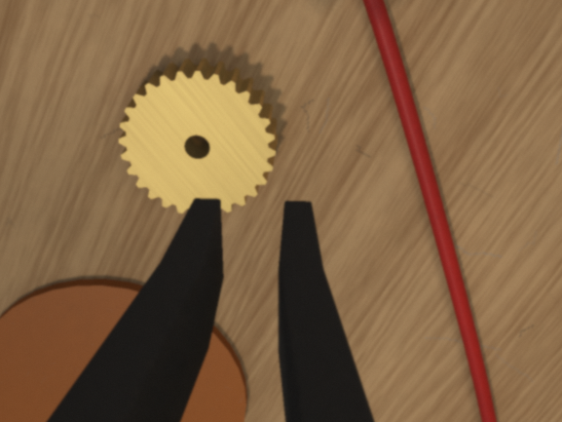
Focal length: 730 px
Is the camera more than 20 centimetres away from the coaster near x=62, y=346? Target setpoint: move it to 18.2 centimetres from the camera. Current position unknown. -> Yep
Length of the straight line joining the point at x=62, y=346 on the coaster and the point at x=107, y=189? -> Around 6.1 centimetres, point to point.
